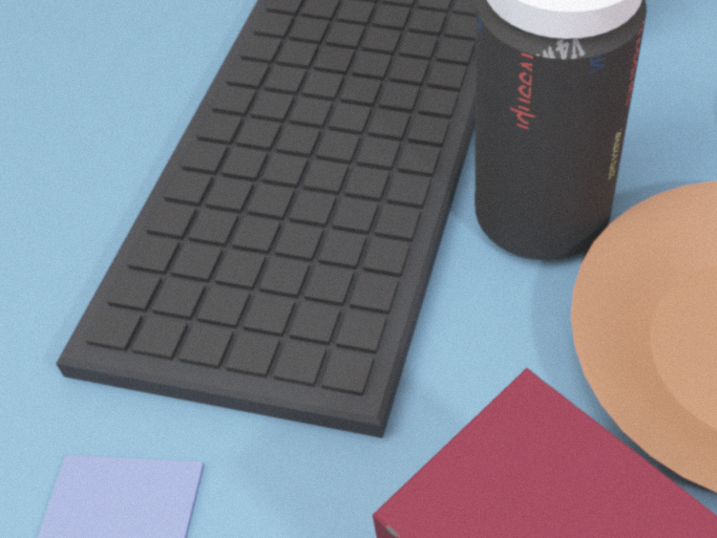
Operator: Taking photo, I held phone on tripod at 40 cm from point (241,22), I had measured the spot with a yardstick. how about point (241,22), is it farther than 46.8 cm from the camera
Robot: No
